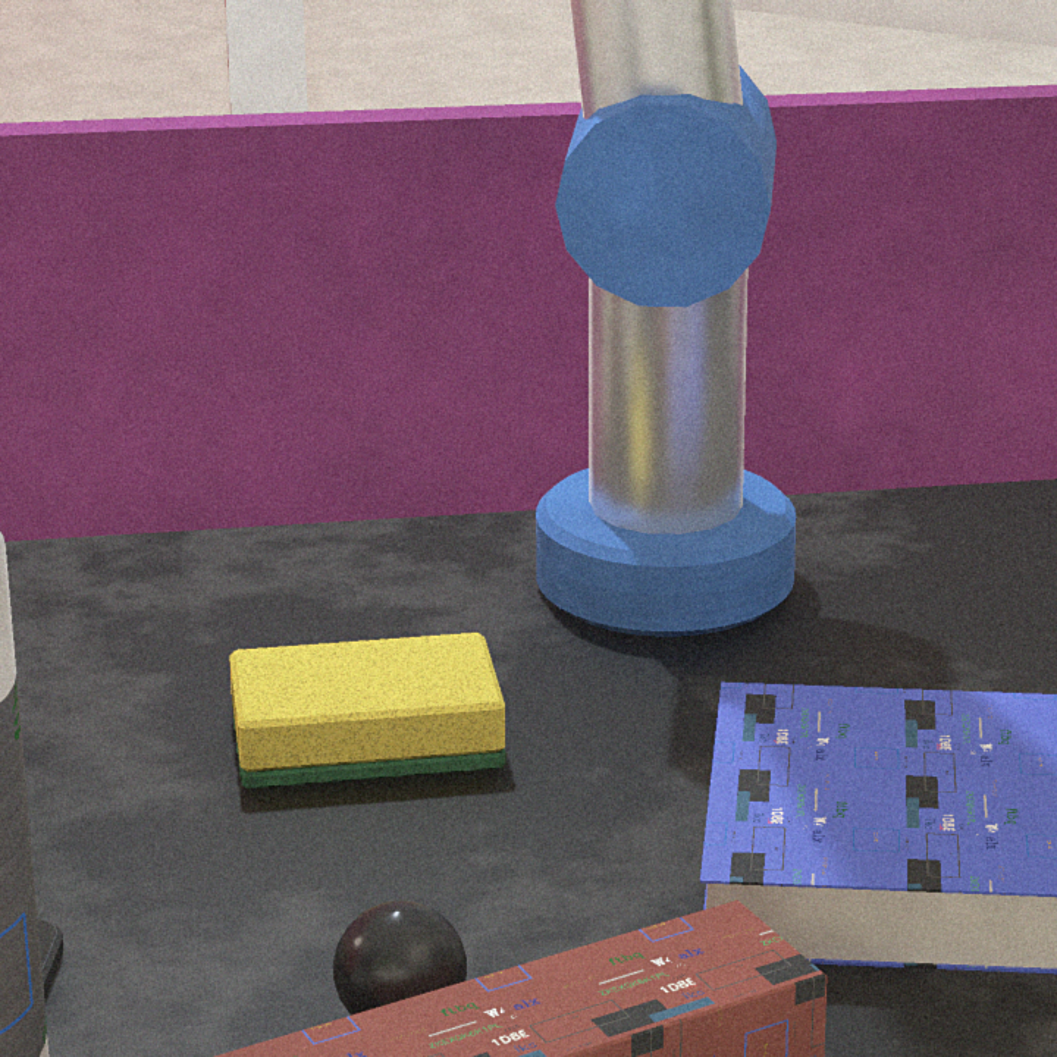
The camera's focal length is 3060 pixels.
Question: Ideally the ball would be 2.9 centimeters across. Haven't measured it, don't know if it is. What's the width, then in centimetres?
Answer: About 3.8 cm across.

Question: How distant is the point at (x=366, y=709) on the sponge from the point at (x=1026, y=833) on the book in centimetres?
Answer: Just about 23.5 cm.

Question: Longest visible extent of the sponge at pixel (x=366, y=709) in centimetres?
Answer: Somewhere around 9.2 cm.

